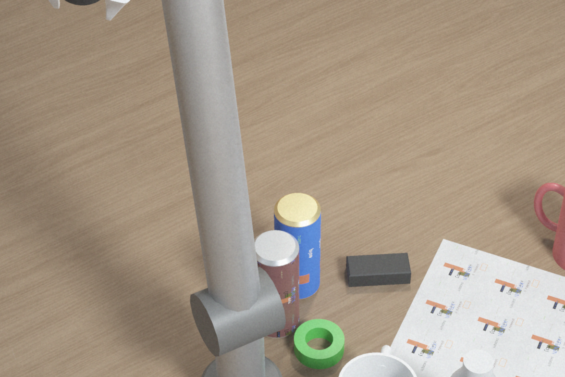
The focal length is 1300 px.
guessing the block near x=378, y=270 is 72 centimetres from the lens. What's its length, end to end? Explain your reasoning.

Distance from the camera ≈ 154.2 cm
Opposite edges: (346, 271), (410, 268)
Span in the image = √((410 − 346)² + (271 − 268)²) = 64 px
Actual span = distance from the camera × span in the image / focal length = 154.2 × 64 / 1300 = 7.6 cm
